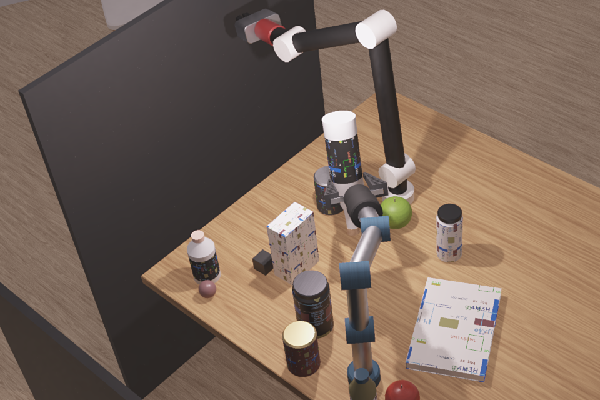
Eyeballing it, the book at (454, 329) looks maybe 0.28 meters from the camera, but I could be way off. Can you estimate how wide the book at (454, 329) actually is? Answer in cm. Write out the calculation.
Distance: about 222.9 cm
Edge pixels: (416, 321), (492, 336)
Size in pixels = sqrt((492 - 416)^2 + (336 - 321)^2) = 77 px
Focal length: about 1010 px
Actual size = distance * size in pixels / focal length = 222.9 * 77 / 1010 = 17.0 cm
